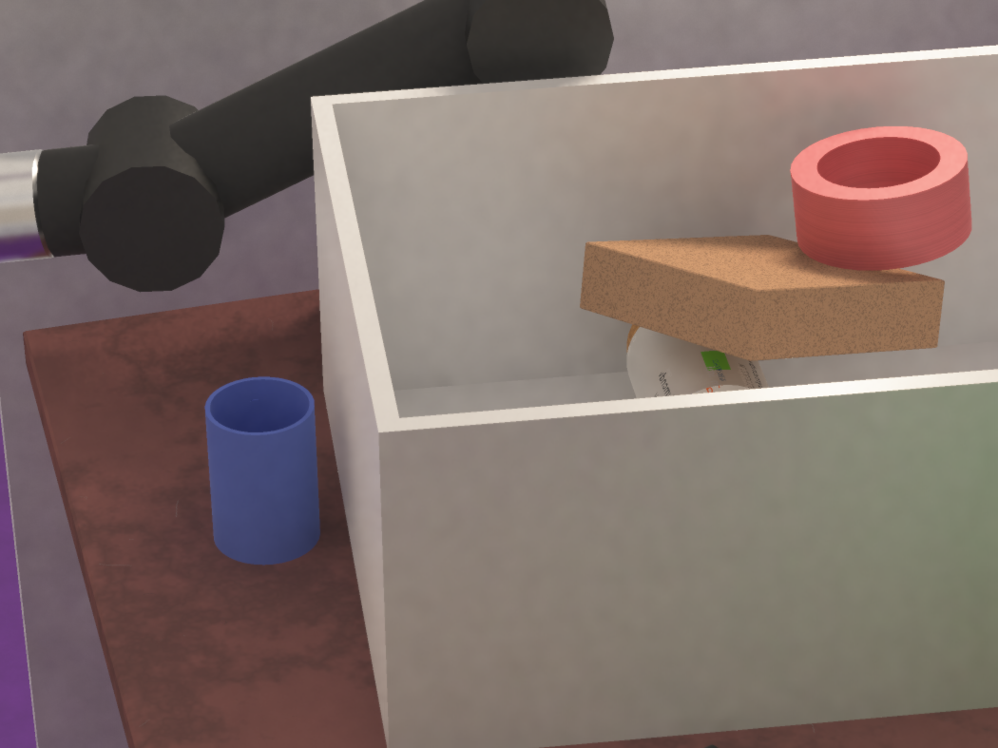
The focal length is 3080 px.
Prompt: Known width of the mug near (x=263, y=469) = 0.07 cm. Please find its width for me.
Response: Roughly 0.07 m. The 0.07 cm figure must have the wrong number or unit.

